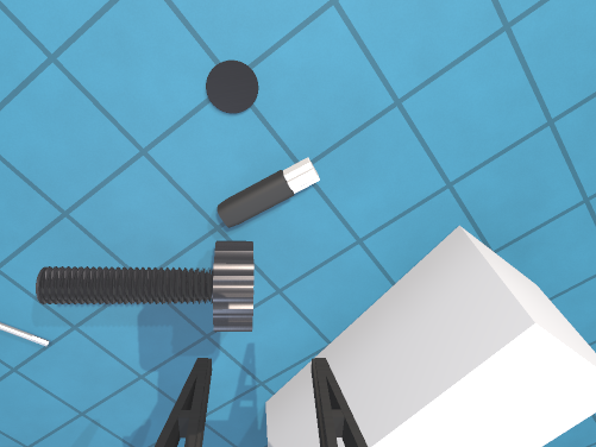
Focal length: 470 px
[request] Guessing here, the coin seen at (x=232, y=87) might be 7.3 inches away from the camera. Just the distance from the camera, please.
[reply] Close to 8.6 inches.
